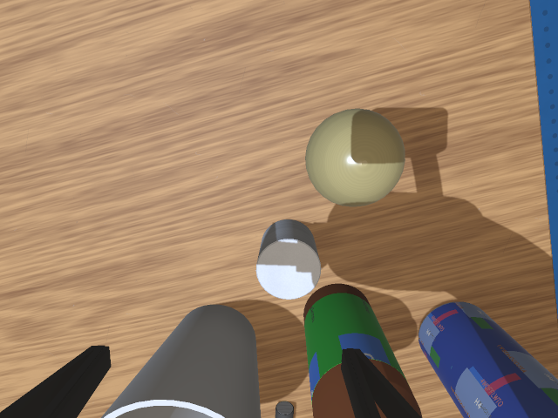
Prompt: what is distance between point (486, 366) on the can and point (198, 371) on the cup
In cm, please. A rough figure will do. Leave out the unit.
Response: 15

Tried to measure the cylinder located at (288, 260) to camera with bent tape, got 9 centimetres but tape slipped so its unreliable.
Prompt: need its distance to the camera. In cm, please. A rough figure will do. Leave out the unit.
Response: 20

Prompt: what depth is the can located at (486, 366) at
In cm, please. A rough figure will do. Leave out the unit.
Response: 19

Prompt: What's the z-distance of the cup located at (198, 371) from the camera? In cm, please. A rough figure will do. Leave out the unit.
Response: 17

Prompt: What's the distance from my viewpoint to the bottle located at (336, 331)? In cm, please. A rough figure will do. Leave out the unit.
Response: 19

